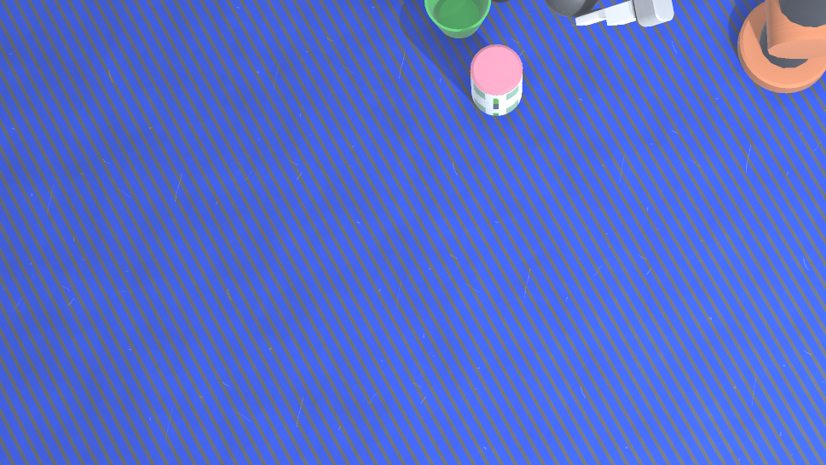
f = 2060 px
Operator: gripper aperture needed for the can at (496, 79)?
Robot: around 6 centimeters
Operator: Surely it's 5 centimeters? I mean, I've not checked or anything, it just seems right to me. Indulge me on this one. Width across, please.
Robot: around 6 centimeters
